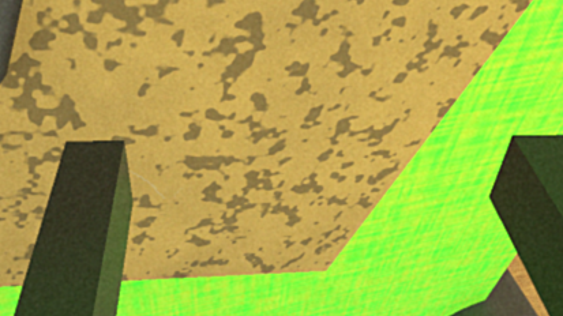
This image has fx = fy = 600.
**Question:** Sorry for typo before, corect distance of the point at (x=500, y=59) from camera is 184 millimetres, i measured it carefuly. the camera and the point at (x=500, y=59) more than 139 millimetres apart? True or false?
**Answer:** true

